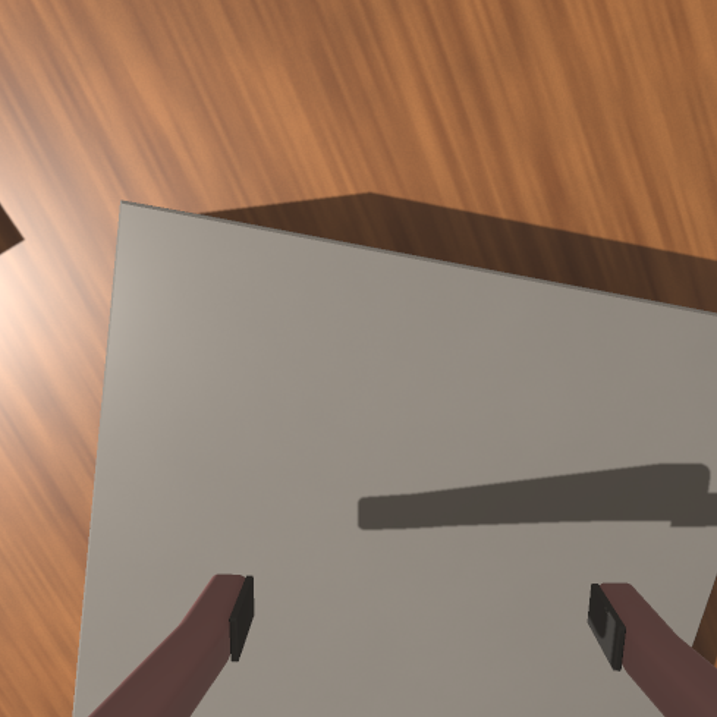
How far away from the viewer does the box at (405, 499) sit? about 164 mm
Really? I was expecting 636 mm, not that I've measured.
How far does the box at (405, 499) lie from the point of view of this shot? about 164 mm
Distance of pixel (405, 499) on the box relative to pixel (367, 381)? about 36 mm
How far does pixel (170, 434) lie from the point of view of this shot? about 159 mm
